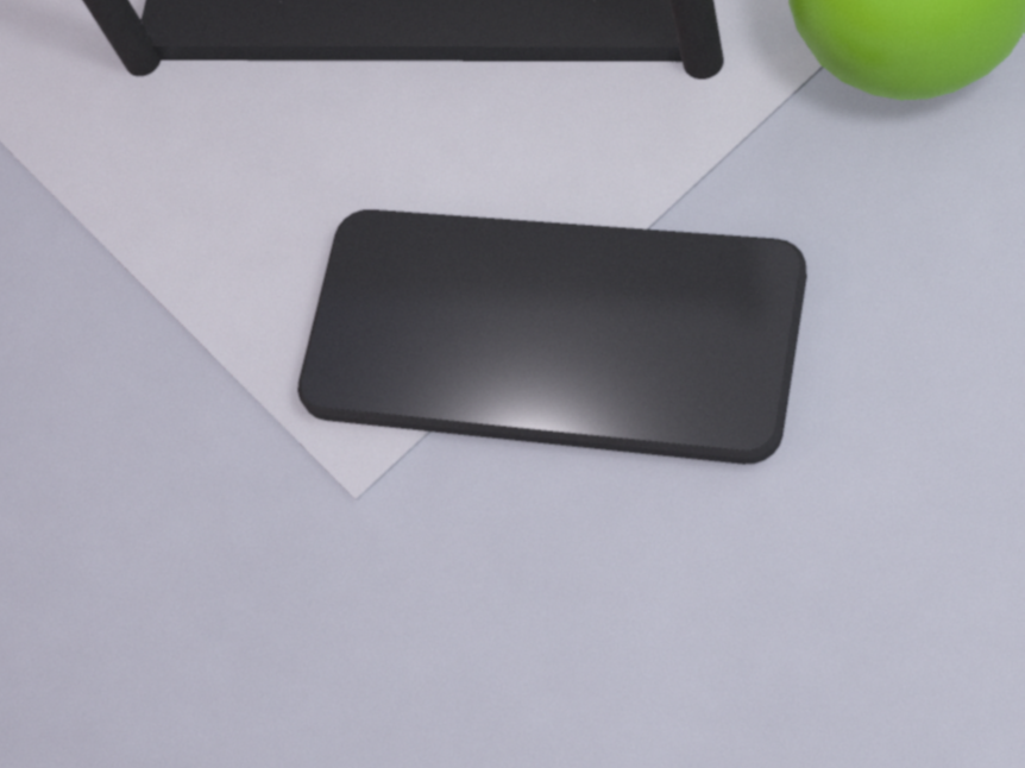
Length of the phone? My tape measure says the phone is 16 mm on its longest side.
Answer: I think there's been a mix-up: it looks like 15.5cm, not 16 mm.
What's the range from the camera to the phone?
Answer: 65.3cm
